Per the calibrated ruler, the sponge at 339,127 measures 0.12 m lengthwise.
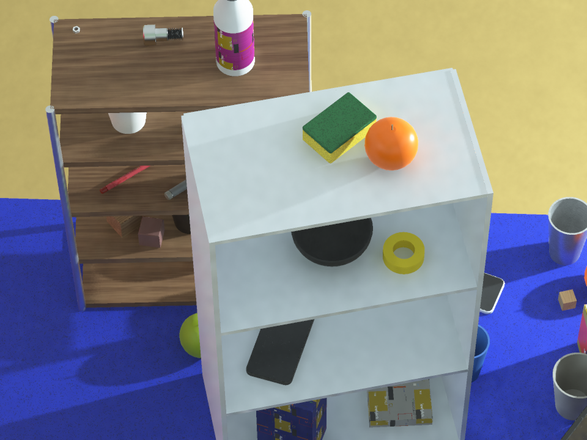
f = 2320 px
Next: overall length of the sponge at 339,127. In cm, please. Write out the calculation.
Actual span ~ 12.0 cm (as stated)
Answer: 12.0 cm
